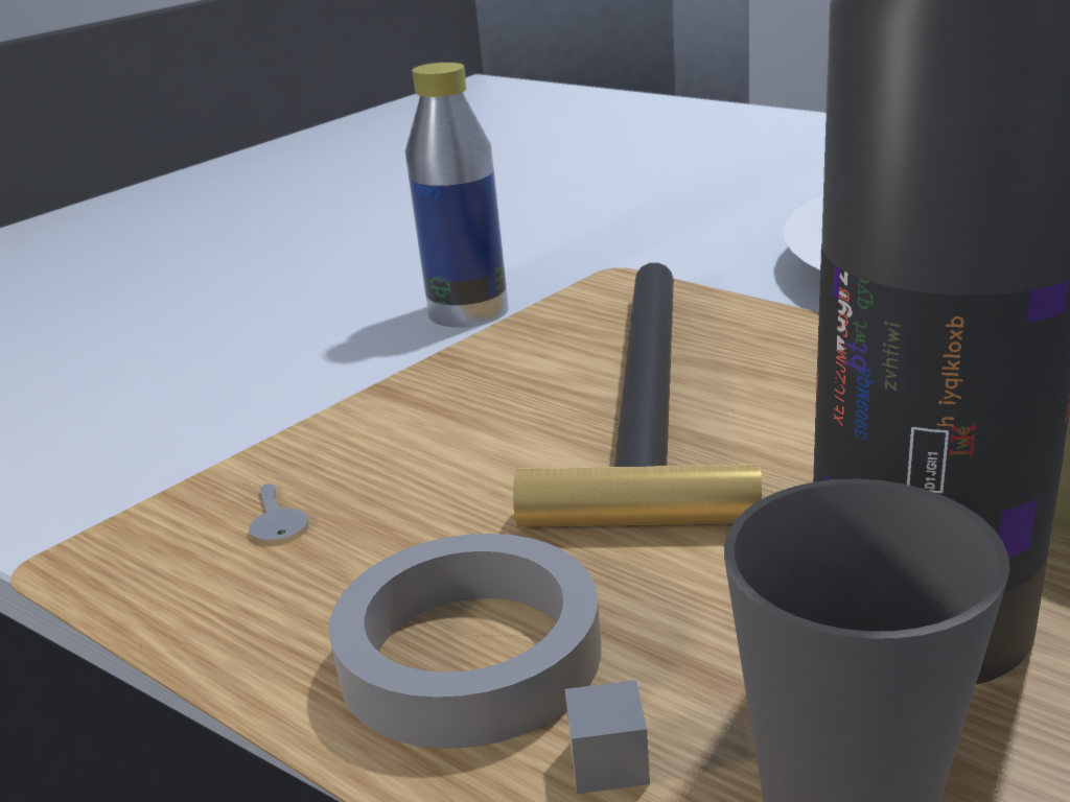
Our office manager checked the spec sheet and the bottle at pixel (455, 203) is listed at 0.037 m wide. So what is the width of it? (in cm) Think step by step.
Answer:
Actual span ~ 3.7 cm (as stated)
So the width is 3.7 cm.
